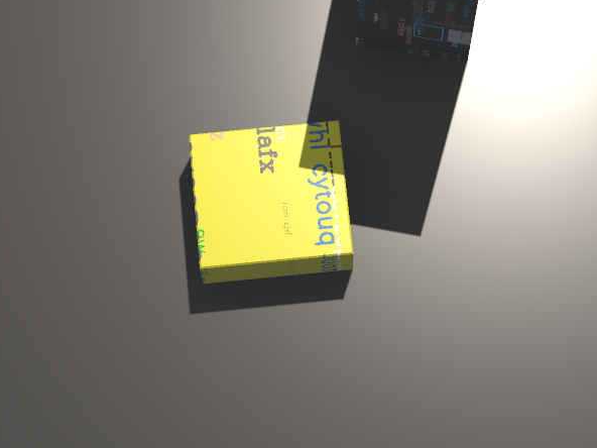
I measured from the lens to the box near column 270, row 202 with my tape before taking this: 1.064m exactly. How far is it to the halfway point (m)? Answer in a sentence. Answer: That would be 0.532m.
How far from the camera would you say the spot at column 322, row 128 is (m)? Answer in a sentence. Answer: The depth of the spot at column 322, row 128 is 1.077m.
